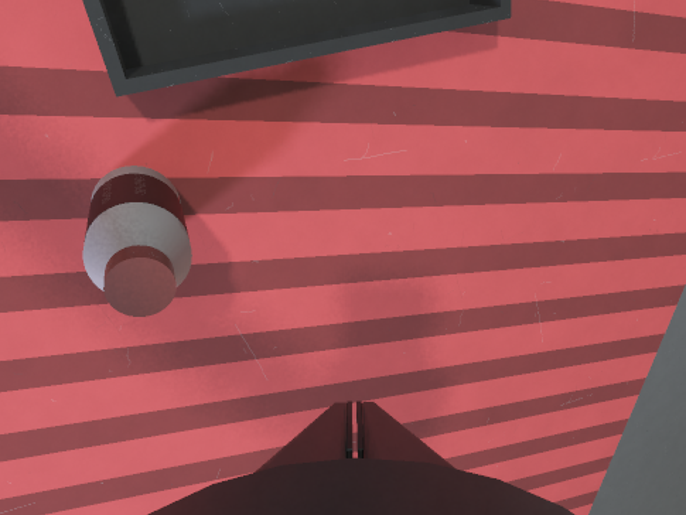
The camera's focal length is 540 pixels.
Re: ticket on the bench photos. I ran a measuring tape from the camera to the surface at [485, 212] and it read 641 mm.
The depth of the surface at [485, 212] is 641 mm.
